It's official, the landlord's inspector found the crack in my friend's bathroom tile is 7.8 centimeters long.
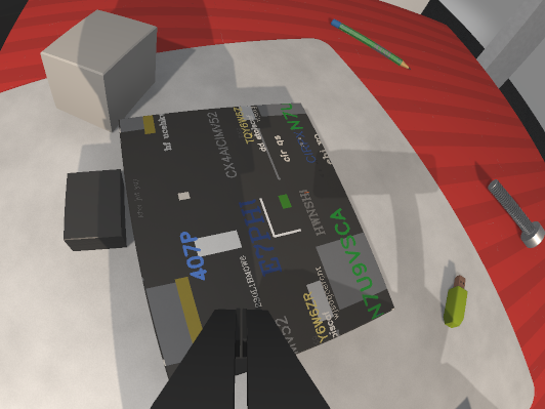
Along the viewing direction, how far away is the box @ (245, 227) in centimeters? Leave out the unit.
17.4
